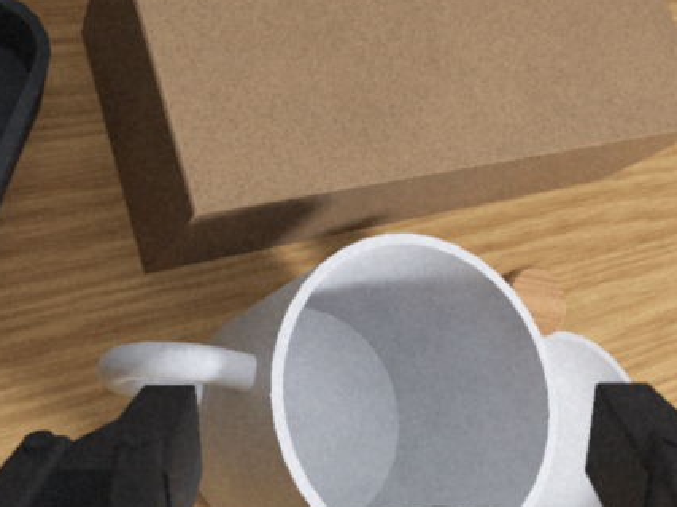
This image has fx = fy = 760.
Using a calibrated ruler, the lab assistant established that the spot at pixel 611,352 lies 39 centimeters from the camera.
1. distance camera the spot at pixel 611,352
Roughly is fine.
39 centimeters
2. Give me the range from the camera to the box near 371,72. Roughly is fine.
28 centimeters
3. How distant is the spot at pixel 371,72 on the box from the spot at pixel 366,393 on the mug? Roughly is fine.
13 centimeters
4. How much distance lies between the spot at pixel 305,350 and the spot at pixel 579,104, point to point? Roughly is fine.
15 centimeters
